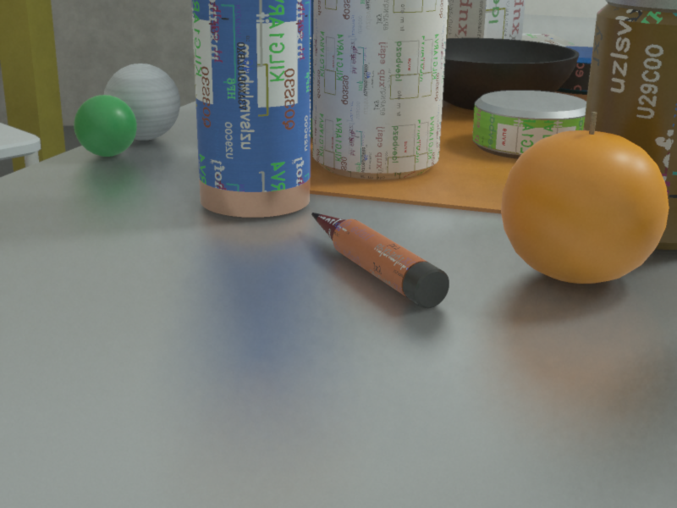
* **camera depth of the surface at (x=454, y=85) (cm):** 75.6
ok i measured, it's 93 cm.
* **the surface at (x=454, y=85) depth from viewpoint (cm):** 93
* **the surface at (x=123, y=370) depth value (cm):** 42.7
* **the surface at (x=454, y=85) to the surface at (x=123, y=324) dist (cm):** 55.5
